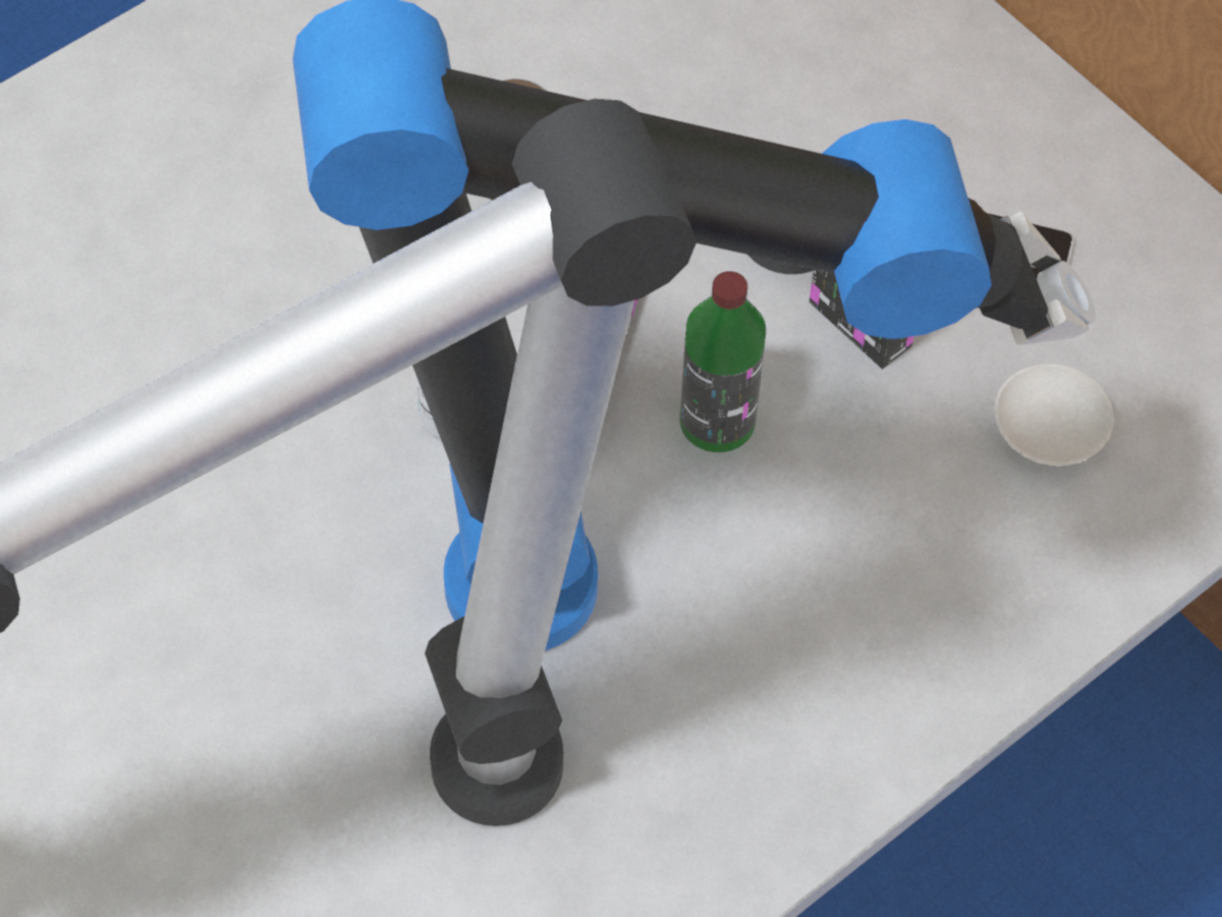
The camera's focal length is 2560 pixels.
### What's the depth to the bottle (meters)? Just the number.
2.18

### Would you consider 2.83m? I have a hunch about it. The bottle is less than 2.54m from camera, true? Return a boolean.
True

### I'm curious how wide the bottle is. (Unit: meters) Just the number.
0.07

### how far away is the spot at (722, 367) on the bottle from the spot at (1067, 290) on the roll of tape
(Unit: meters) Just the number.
0.35

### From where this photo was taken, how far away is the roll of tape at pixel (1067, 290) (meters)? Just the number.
1.95

